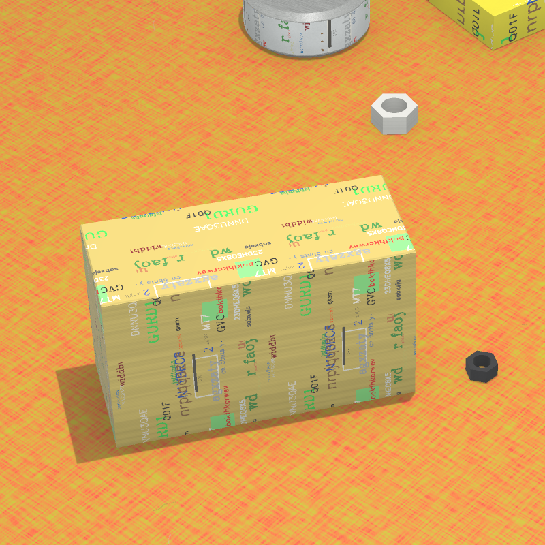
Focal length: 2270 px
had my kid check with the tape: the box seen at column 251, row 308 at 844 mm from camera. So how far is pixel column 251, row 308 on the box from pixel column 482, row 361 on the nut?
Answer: 110 mm
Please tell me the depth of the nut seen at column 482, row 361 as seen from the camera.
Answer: 906 mm
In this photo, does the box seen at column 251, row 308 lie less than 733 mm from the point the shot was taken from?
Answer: No
